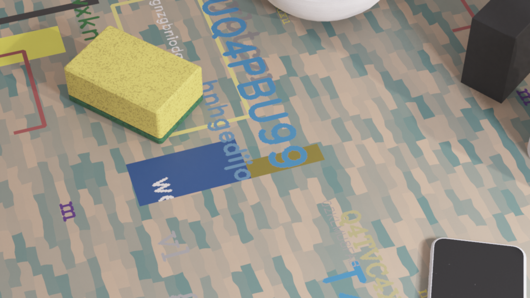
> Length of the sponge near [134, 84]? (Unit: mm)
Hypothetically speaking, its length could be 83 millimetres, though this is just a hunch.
104 millimetres
